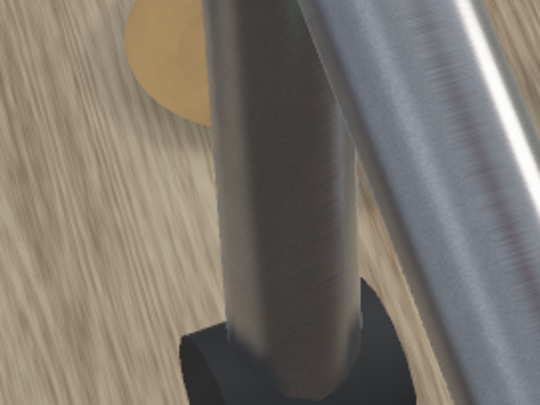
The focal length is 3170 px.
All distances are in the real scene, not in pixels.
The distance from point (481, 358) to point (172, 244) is 78 cm.
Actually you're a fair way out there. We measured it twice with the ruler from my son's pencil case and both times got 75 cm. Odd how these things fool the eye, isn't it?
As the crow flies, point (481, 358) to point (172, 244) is 75 cm.
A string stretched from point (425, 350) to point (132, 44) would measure 30 cm.
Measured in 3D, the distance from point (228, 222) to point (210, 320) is 34 cm.
